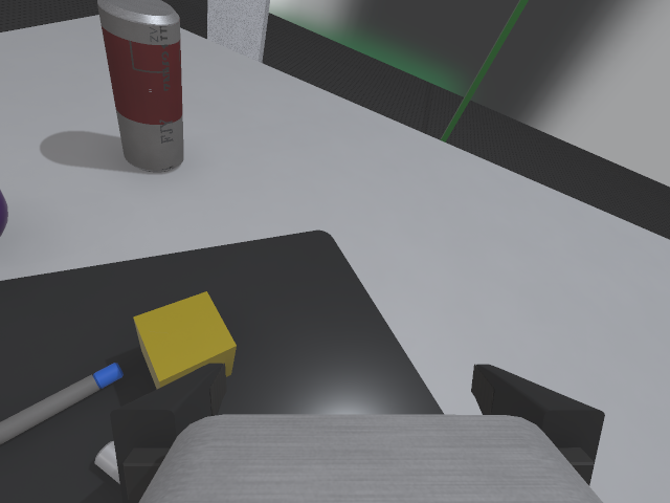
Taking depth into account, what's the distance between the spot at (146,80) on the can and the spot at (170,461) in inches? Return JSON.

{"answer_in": 11.1}

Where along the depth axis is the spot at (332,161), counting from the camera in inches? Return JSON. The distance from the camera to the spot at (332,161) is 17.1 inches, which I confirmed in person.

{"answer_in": 17.1}

